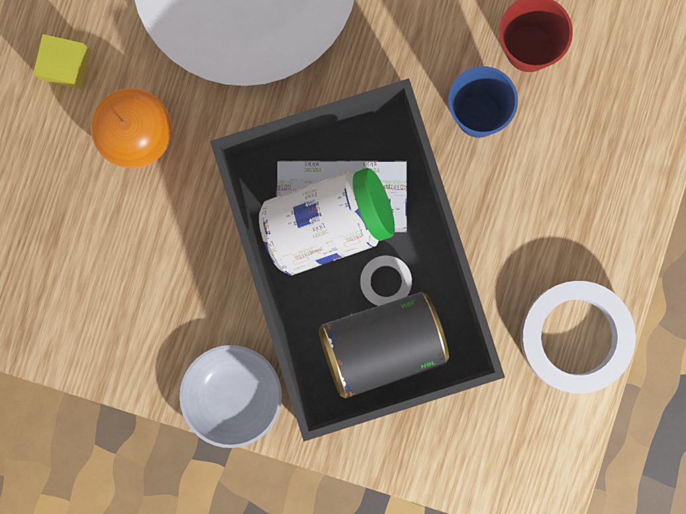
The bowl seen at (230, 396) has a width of 0.1 metres.
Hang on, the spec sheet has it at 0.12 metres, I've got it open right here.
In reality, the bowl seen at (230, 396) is 0.12 metres wide.
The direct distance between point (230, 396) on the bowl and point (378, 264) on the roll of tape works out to 0.24 metres.
